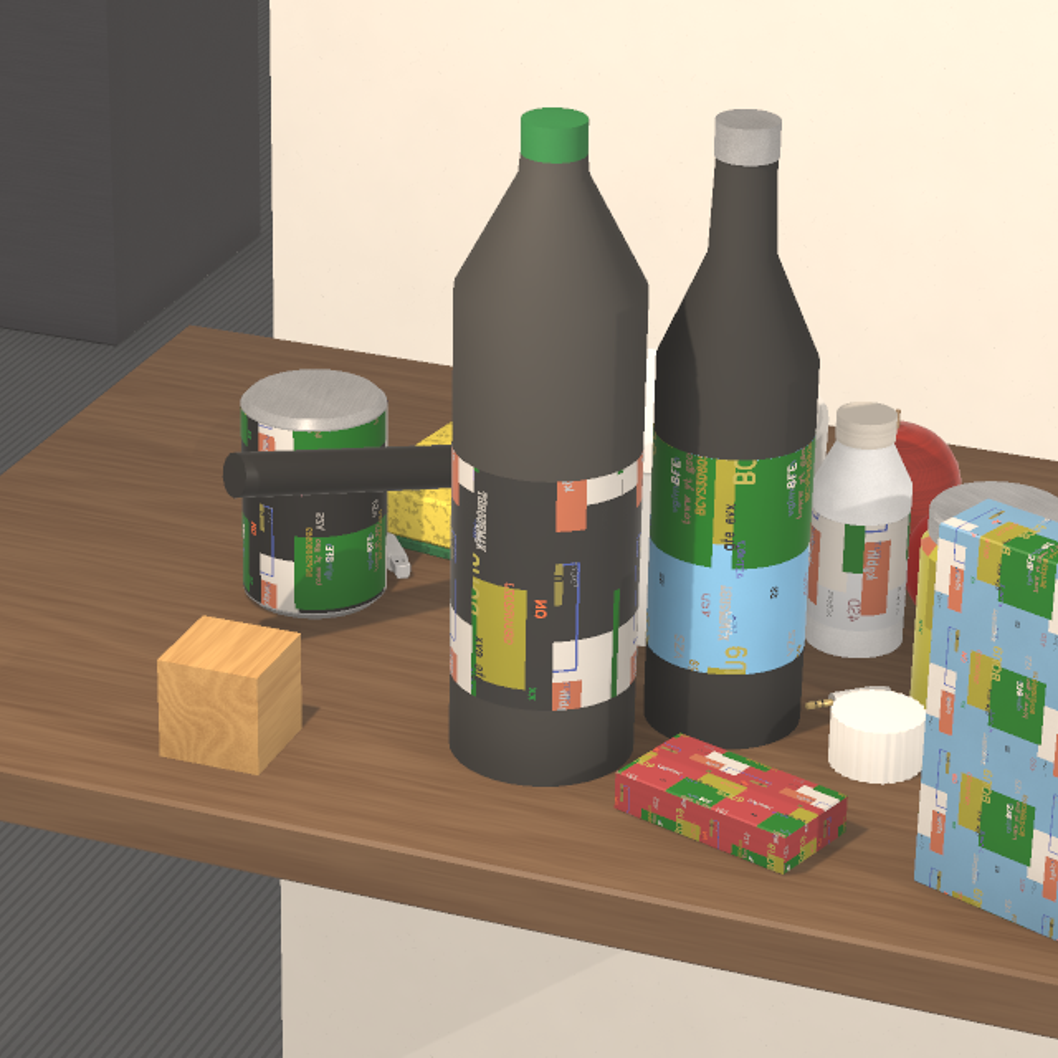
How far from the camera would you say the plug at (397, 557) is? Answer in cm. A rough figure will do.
Approximately 189 cm
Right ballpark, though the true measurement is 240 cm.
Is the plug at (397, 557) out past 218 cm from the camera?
Yep
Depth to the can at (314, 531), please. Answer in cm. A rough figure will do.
Approximately 231 cm
